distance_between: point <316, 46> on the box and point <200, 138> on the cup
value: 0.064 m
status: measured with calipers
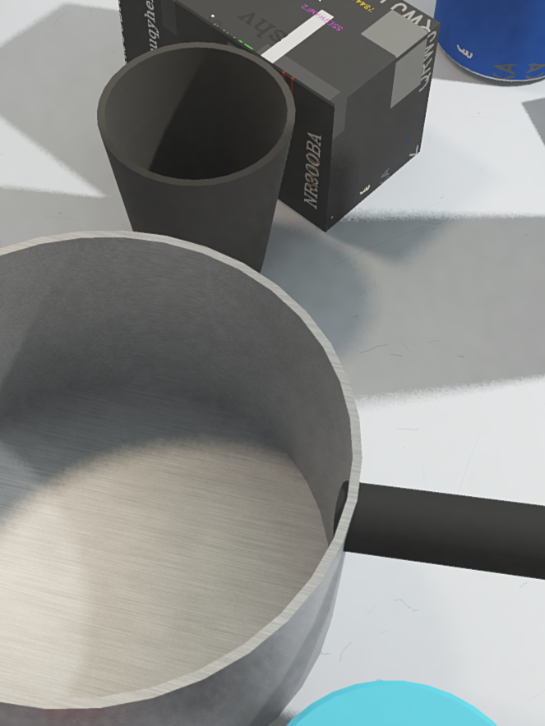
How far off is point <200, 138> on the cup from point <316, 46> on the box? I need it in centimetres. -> 6.4
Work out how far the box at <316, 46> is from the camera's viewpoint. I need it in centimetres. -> 52.9
